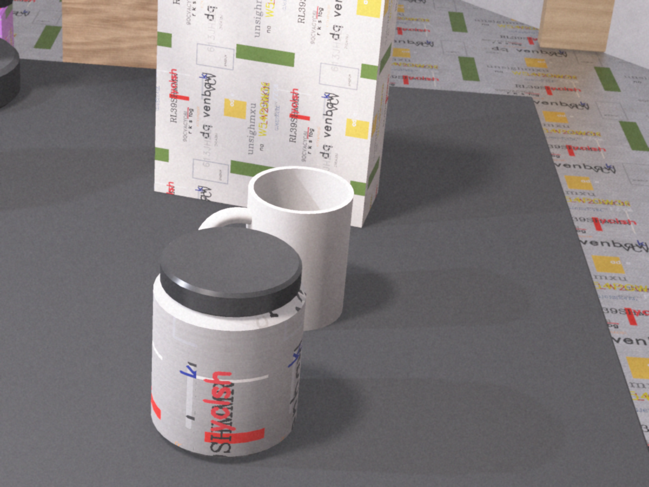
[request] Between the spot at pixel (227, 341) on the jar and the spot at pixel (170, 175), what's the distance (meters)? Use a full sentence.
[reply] Measured point to point, the spot at pixel (227, 341) on the jar and the spot at pixel (170, 175) are 0.341 m apart.
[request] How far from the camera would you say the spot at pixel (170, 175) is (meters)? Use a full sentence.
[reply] Along the camera's viewing axis, the spot at pixel (170, 175) is 1.038 m out.
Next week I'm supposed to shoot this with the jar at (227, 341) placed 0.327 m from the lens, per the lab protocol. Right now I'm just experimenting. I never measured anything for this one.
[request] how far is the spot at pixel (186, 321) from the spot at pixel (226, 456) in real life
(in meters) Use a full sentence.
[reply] The 3D distance between the spot at pixel (226, 456) and the spot at pixel (186, 321) comes to 0.087 m.
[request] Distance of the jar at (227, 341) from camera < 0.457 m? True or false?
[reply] false
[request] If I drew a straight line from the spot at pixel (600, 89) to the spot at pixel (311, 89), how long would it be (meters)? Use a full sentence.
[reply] Taking depth into account, the spot at pixel (600, 89) and the spot at pixel (311, 89) are 2.453 m apart.
